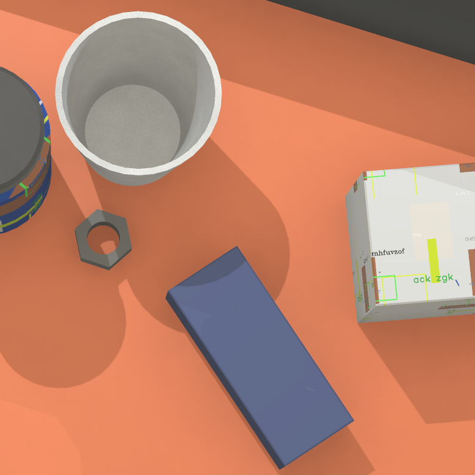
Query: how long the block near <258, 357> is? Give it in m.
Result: Around 0.1 meters long.
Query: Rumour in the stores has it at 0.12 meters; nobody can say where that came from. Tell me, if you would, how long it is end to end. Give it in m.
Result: 0.1 meters, roughly.
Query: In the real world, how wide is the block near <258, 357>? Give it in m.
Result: Something like 0.04 meters.
